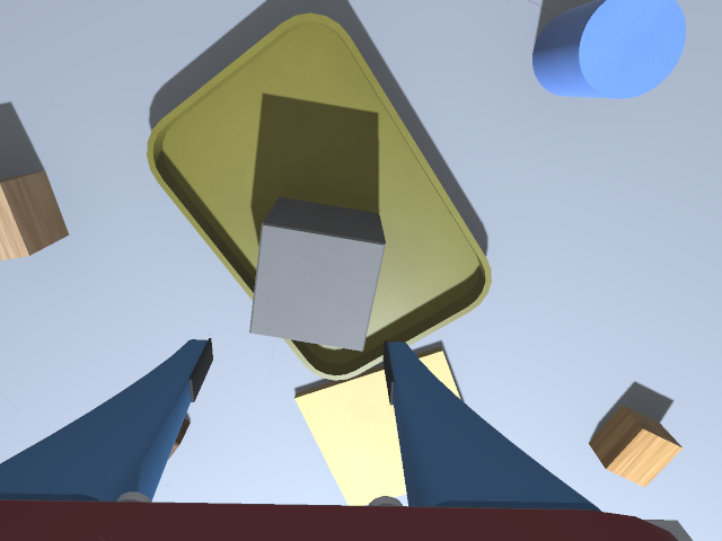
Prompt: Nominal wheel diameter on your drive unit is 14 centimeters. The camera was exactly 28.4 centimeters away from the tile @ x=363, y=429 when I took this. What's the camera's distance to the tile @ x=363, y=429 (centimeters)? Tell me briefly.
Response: The answer is 28.4 centimeters.

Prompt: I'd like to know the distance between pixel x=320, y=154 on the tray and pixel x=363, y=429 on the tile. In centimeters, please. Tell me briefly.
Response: Straight line: 15.8 centimeters.

